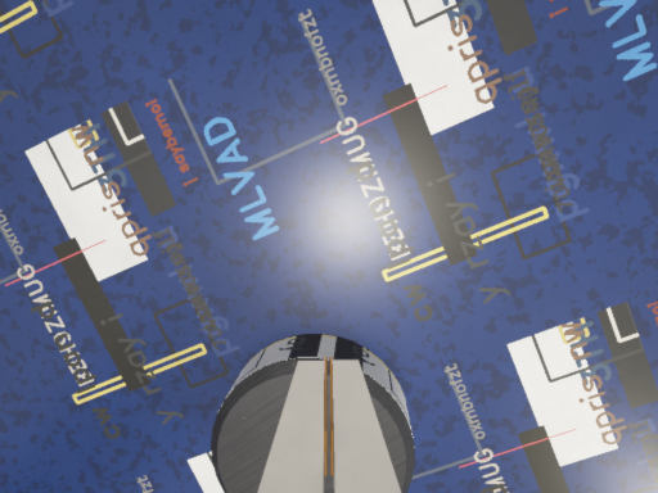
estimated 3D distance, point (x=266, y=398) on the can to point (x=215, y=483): 8 cm
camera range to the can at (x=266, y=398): 17 cm
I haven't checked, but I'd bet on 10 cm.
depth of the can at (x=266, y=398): 17 cm
